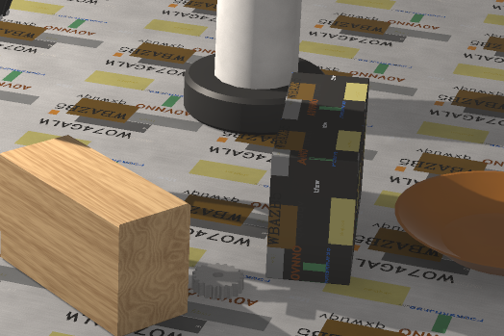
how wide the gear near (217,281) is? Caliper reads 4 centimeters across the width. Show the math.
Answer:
Physical size = 4.0 cm (your figure)
Answer: 4.0 cm
